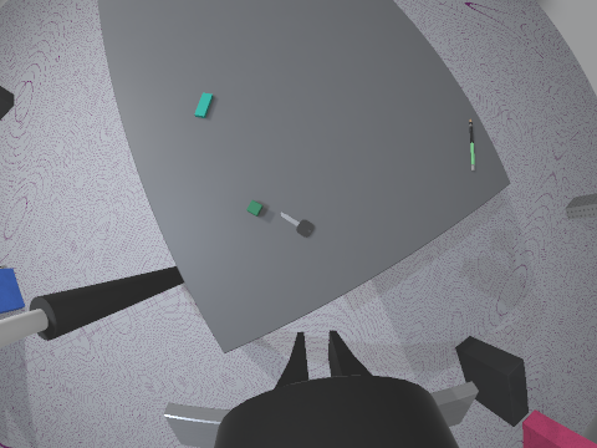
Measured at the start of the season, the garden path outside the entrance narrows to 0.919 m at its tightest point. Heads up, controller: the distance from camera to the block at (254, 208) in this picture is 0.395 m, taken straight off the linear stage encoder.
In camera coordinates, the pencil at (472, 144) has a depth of 0.45 m.
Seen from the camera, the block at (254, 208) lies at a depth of 0.395 m.
